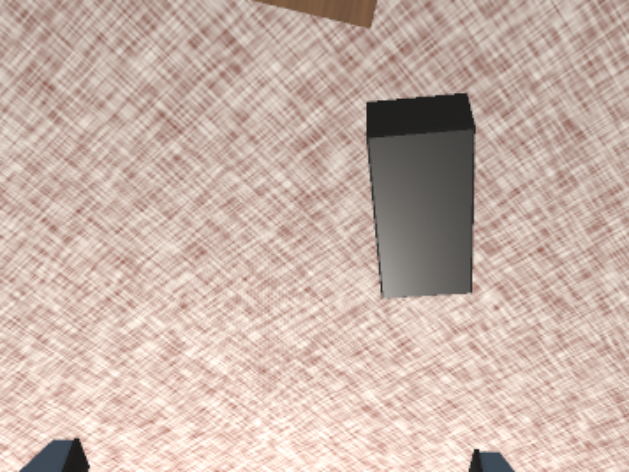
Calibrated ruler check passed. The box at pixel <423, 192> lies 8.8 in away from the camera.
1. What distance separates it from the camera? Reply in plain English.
The depth at the box at pixel <423, 192> is 8.8 in.
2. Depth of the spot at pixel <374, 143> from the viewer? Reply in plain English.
The spot at pixel <374, 143> has a depth from the camera of 8.5 in.
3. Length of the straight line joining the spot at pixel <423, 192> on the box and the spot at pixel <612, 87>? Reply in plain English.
From the spot at pixel <423, 192> on the box to the spot at pixel <612, 87> it is 2.8 in.
